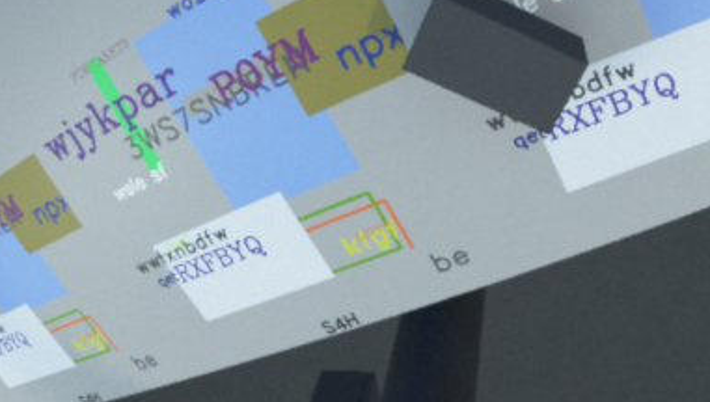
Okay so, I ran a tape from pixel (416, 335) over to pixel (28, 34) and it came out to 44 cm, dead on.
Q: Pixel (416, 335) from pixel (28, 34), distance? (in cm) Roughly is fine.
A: 44 cm.
